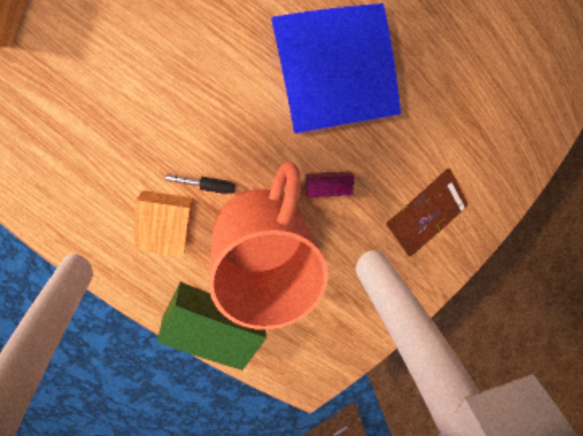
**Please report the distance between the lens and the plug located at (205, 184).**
0.285 m

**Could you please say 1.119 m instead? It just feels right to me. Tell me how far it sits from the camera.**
0.285 m

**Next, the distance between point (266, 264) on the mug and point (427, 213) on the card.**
0.169 m

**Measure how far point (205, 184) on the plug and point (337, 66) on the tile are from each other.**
0.145 m

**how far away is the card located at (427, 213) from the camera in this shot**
0.347 m

